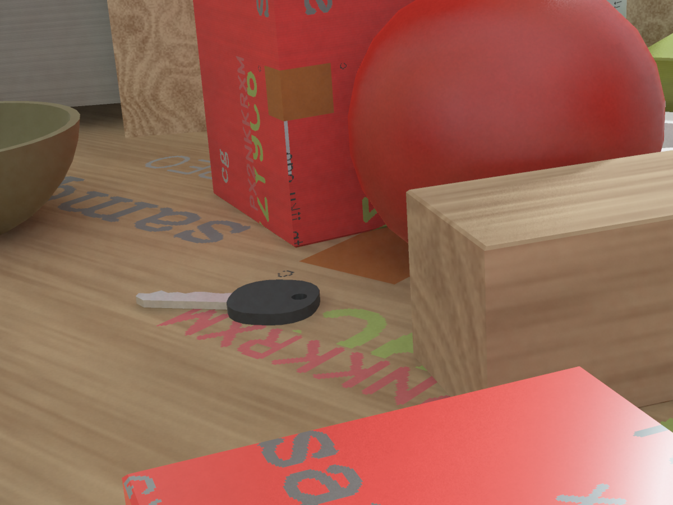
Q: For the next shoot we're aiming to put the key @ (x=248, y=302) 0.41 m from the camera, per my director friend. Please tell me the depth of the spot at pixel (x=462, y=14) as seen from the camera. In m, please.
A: Estimated at 0.257 m.
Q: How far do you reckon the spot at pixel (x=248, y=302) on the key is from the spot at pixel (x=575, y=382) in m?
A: Estimated: 0.119 m.
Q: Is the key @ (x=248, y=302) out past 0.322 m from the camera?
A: no
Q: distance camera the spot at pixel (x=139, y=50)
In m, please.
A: Estimated at 0.452 m.
